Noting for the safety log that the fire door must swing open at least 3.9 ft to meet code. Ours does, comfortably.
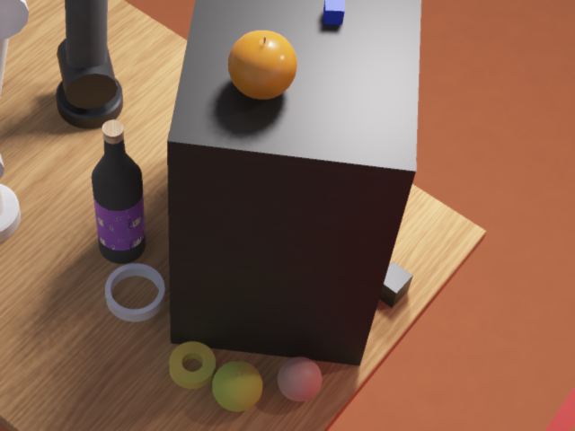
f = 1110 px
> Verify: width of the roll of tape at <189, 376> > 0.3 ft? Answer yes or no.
no
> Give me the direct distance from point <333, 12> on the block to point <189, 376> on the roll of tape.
That's roughly 2 ft.
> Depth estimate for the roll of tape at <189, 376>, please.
Maybe 5.5 ft.
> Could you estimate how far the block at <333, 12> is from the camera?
It's 4.7 ft away.
